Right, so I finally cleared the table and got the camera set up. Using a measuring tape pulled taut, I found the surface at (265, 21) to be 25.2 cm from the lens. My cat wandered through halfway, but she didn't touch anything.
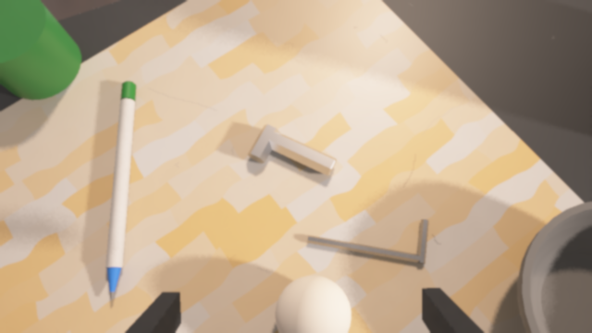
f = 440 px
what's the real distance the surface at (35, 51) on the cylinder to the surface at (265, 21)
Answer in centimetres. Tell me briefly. Straight line: 11.8 cm.
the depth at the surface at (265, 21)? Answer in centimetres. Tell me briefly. The camera is 25.2 cm from the surface at (265, 21).
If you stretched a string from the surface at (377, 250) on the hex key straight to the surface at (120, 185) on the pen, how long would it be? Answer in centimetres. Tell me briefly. I get 12.6 cm.
